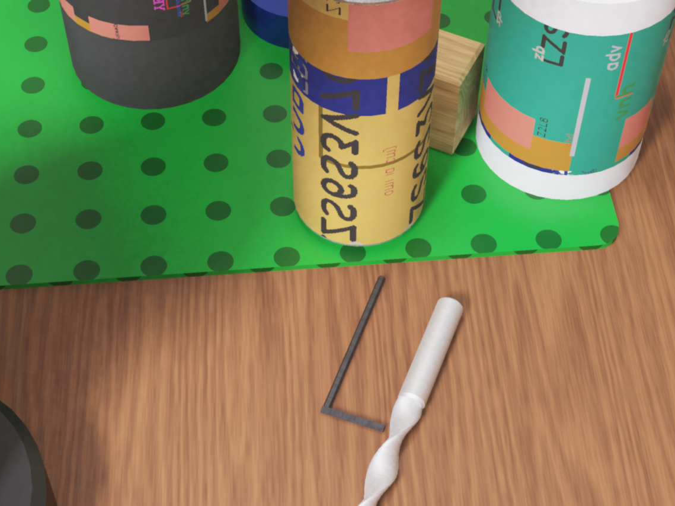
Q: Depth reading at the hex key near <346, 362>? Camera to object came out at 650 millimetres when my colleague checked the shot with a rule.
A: The answer is 650 millimetres.
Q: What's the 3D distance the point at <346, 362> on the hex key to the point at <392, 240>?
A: 81 millimetres
